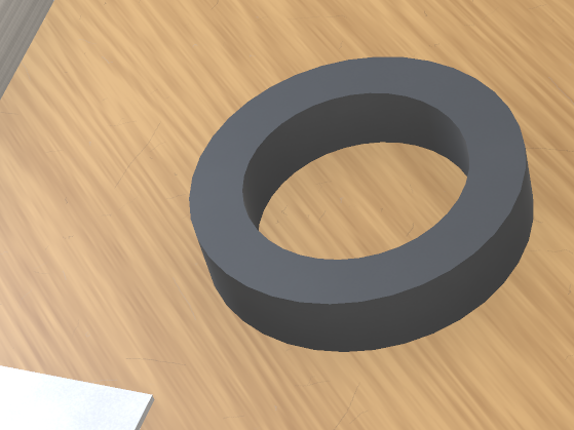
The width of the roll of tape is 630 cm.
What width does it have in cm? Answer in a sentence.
That 630 cm doesn't fit this picture. I'd estimate 11 cm.
